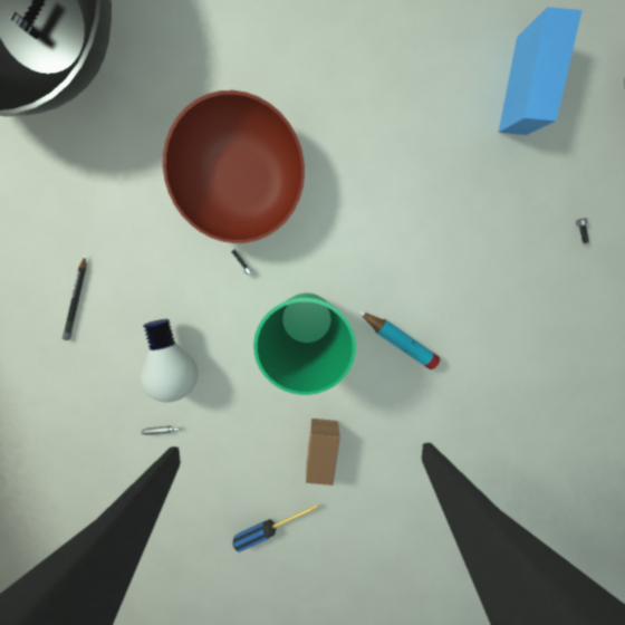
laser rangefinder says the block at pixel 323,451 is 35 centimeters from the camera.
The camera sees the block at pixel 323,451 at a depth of 35 centimeters.
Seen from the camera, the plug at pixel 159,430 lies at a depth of 37.2 centimeters.
